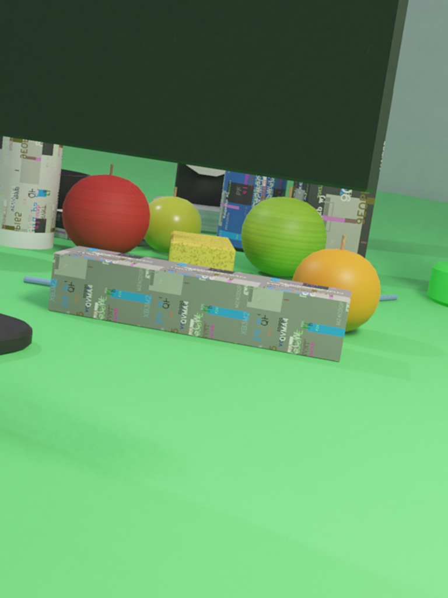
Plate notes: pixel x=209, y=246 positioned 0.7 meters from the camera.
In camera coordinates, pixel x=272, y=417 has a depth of 0.359 meters.
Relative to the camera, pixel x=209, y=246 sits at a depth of 0.7 meters.
